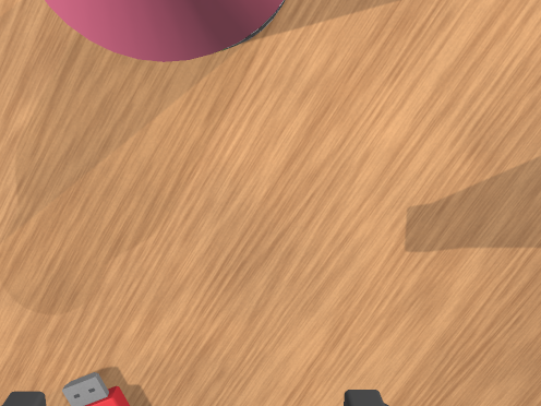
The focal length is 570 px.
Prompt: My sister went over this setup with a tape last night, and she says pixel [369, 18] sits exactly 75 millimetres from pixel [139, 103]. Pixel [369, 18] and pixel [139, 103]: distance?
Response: 75 millimetres

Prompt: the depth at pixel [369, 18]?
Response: 173 millimetres

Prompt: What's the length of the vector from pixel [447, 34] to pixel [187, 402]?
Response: 154 millimetres

